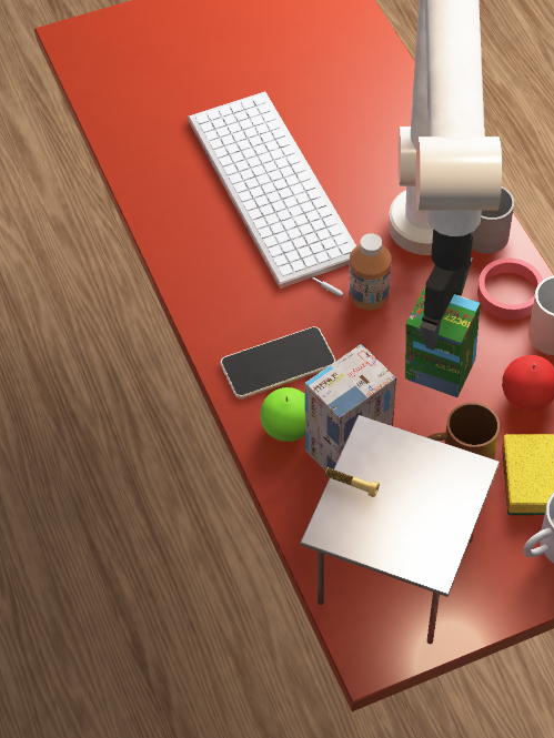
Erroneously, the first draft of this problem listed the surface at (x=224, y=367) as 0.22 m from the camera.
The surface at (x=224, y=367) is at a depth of 2.2 m.
